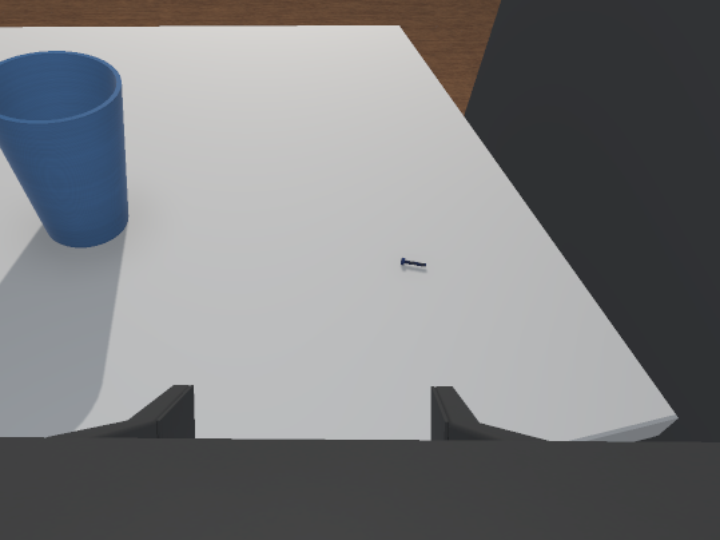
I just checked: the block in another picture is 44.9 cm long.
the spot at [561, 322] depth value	41.9 cm
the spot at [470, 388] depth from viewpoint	37 cm
